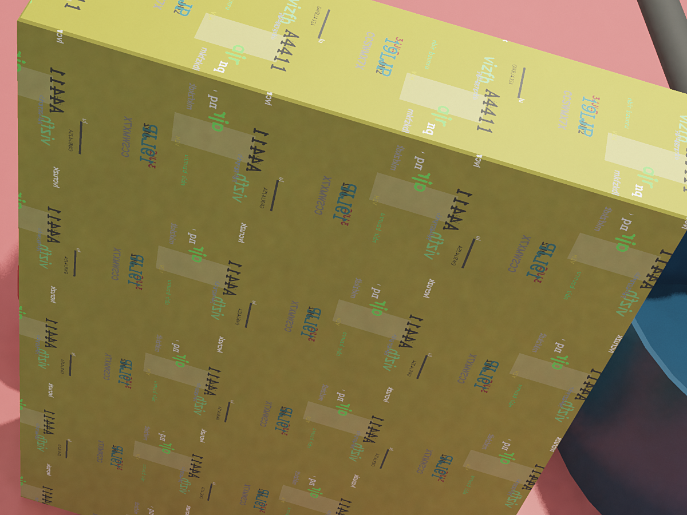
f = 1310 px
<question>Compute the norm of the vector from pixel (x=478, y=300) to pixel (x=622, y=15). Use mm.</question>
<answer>548</answer>
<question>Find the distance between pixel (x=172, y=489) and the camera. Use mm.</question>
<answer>572</answer>
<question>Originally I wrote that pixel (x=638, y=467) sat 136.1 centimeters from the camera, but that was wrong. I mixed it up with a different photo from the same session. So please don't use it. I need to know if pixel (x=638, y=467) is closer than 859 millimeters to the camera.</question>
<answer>yes</answer>
